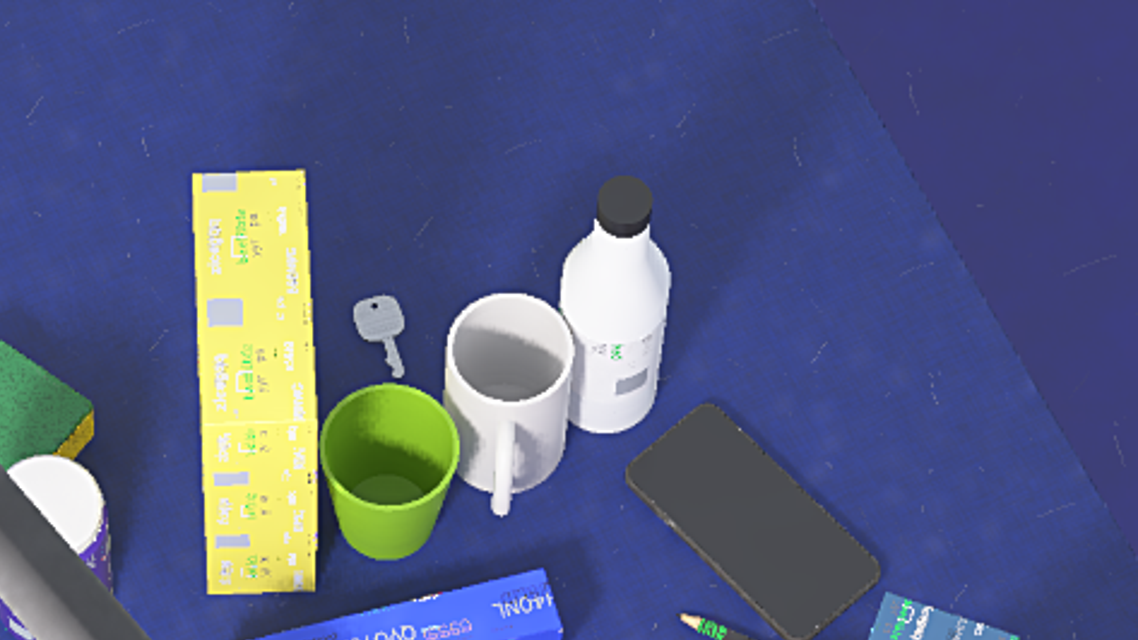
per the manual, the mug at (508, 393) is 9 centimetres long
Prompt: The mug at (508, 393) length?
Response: 9 centimetres

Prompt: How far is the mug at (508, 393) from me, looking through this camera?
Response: 248 centimetres

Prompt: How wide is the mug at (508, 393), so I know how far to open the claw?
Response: 5 centimetres

